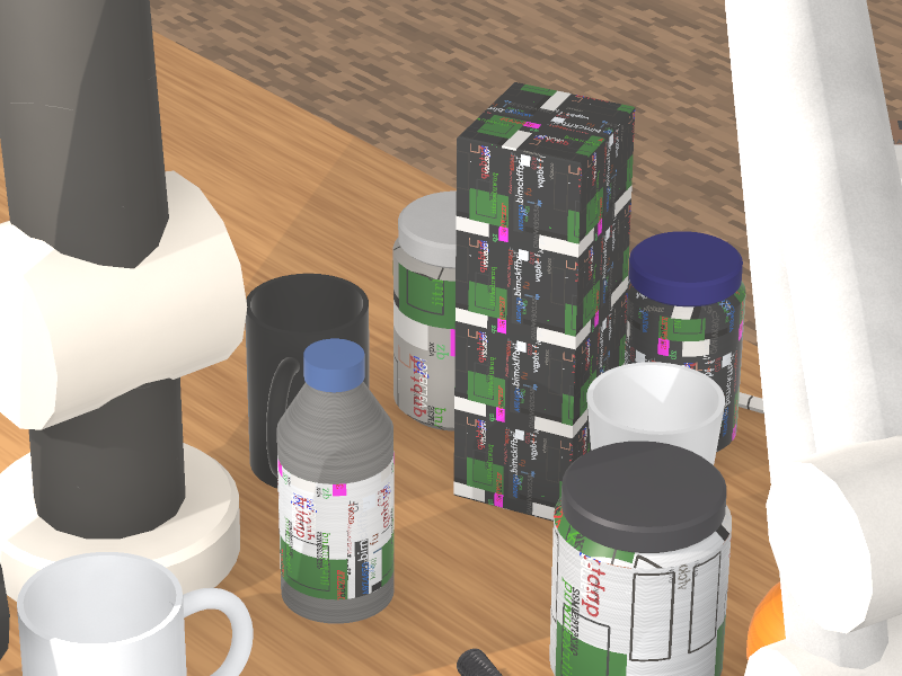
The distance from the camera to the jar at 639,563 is 1.42 metres.
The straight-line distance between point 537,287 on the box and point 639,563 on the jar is 0.19 metres.
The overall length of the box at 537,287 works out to 0.23 metres.
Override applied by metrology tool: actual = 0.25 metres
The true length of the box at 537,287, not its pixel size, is 0.25 metres.
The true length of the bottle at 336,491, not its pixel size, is 0.16 metres.
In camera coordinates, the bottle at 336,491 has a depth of 1.62 metres.
